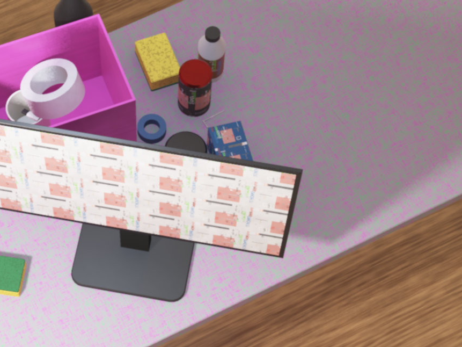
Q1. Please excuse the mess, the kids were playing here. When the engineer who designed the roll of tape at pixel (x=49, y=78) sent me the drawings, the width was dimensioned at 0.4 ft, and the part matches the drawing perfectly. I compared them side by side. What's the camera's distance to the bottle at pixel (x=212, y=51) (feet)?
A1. 9.3 ft.

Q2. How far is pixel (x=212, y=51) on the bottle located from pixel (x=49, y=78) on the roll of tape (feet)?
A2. 1.2 ft.

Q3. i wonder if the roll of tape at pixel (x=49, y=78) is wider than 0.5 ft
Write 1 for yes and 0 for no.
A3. 0

